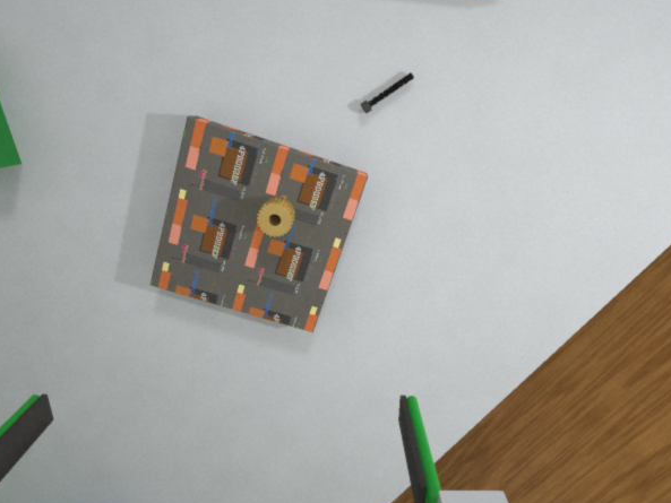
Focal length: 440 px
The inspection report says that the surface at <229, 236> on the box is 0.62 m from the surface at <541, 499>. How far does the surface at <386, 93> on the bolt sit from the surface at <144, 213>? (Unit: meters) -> 0.214 m
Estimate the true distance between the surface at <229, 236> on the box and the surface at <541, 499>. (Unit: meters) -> 0.62 m
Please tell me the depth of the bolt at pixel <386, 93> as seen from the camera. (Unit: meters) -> 0.32 m
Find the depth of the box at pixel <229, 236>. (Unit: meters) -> 0.337 m
